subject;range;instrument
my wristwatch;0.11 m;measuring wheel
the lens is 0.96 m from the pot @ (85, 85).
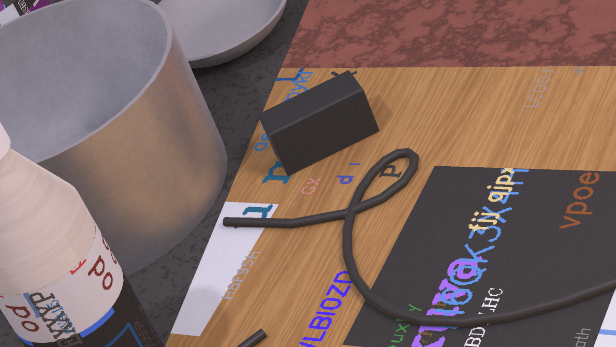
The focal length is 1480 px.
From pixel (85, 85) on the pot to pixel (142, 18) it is 0.08 m.
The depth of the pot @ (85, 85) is 0.96 m.
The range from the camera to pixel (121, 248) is 0.84 m.
